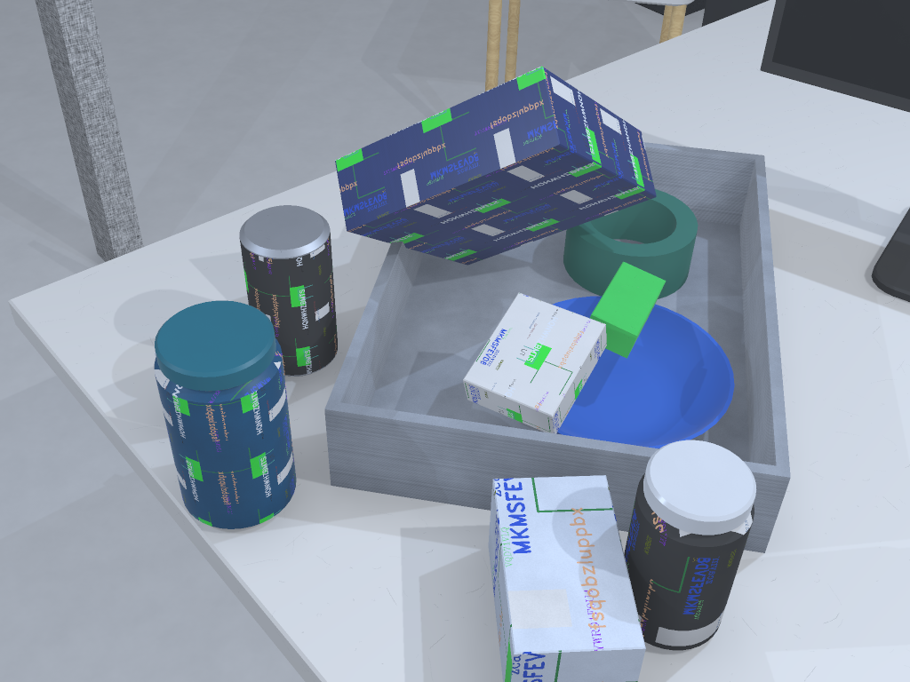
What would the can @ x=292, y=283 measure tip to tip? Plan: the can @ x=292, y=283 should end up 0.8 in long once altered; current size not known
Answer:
5.2 in.
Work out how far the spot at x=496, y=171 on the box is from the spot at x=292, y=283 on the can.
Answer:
6.6 in.
